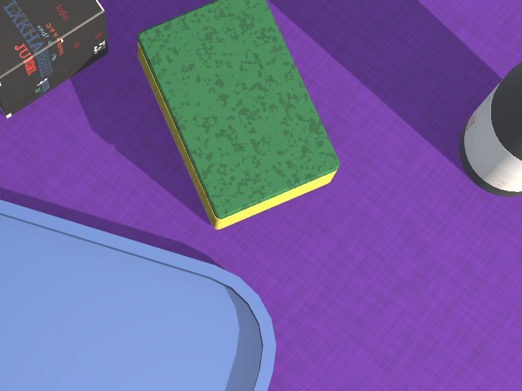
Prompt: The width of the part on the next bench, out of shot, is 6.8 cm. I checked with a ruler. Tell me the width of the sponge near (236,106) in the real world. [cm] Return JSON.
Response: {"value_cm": 6.6}

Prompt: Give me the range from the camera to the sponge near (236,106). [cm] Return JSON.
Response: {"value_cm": 78.2}

